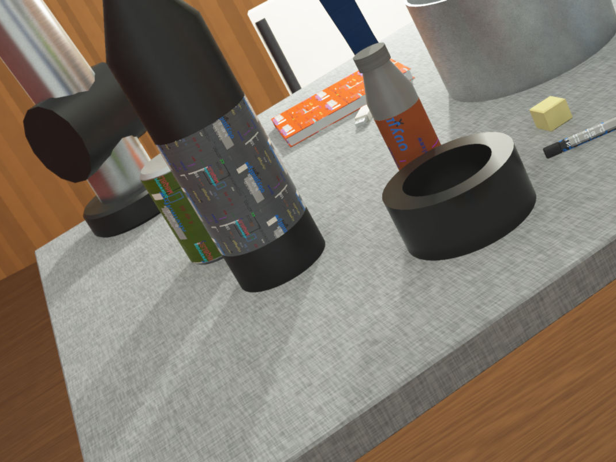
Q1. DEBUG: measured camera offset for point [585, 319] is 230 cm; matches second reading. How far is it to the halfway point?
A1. It works out to 115 cm.

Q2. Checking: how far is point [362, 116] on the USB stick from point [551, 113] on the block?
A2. It comes to 35.2 cm.

